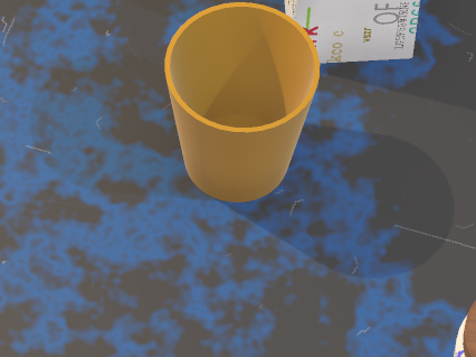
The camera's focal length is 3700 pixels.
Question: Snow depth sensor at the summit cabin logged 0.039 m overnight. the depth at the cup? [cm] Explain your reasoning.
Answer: Physical span ≈ 8.4 cm
Opposite edges: (175, 115), (317, 84)
Span in the image = √((317 − 175)² + (115 − 84)²) = 145 px
Distance = focal length × physical span ÷ span in the image = 3700 × 8.4 ÷ 145 = 214.3 cm
